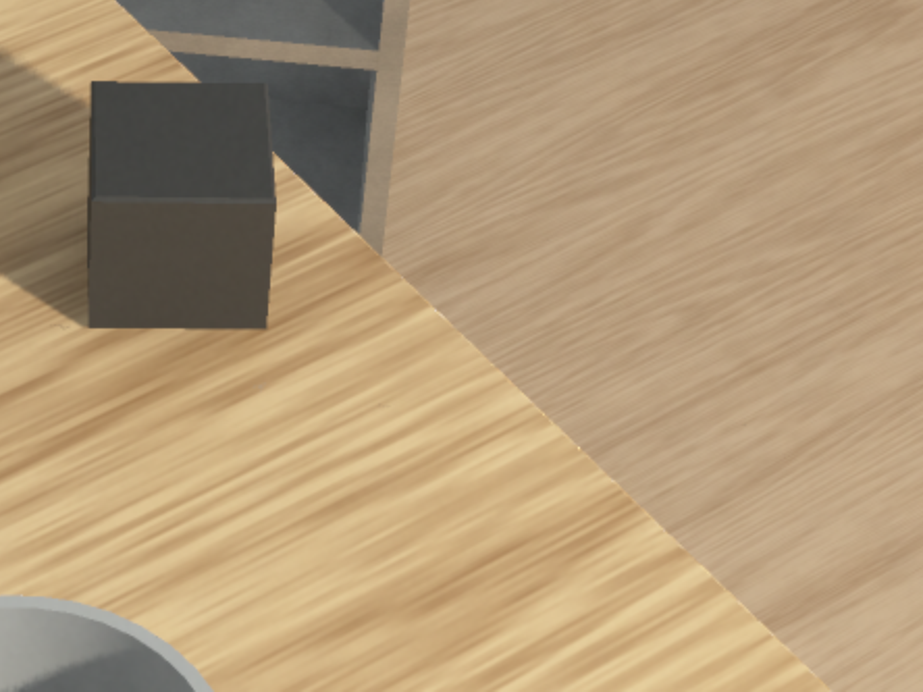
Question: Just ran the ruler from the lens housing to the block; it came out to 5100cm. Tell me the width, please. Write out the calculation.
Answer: 5100cm can't be right, so I'll go by the picture.
Distance ≈ 75.6 cm
Endpoints: (87, 204), (275, 206)
Span in pixels = √((275 - 87)² + (206 - 204)²) = 188 px
Focal length ≈ 3110 px
Real span = distance · span in pixels / focal length = 75.6 · 188 / 3110 = 4.6 cm
